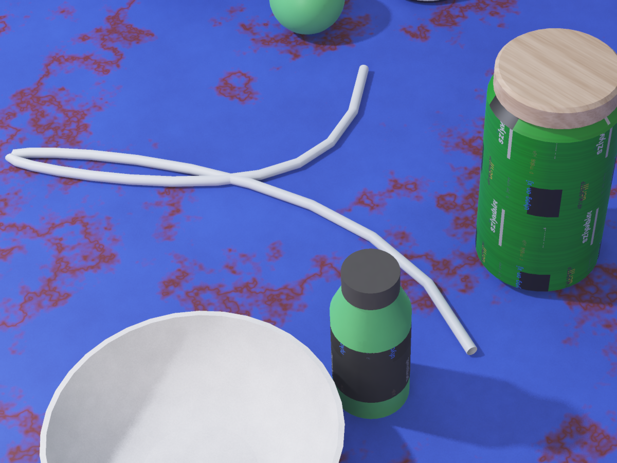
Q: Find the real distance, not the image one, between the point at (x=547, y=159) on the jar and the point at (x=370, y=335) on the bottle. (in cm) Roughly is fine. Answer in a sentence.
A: The point at (x=547, y=159) on the jar and the point at (x=370, y=335) on the bottle are 13 cm apart.
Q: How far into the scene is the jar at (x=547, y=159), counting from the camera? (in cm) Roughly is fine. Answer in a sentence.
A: In camera coordinates, the jar at (x=547, y=159) has a depth of 72 cm.
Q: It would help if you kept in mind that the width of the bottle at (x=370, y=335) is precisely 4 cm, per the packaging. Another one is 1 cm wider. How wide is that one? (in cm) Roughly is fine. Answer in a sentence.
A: It works out to 5 cm.
